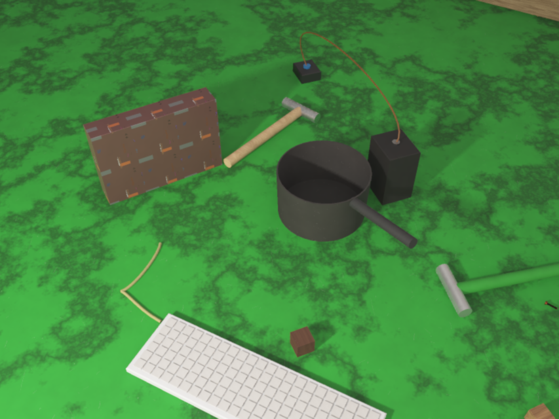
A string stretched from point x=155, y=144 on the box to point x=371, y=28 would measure 92 centimeters.
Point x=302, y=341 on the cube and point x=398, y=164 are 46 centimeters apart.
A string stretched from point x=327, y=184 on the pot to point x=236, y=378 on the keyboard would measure 56 centimeters.
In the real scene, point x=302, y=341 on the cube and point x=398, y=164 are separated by 46 centimeters, point to point.
